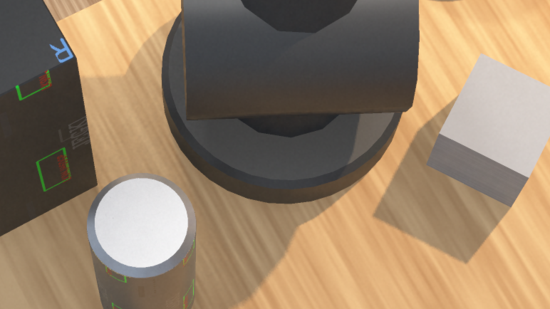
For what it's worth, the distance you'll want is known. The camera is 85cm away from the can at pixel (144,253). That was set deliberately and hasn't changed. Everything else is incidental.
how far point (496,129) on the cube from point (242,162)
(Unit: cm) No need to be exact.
15cm

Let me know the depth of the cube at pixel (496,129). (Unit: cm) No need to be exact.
97cm

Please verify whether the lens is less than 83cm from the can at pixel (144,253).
No

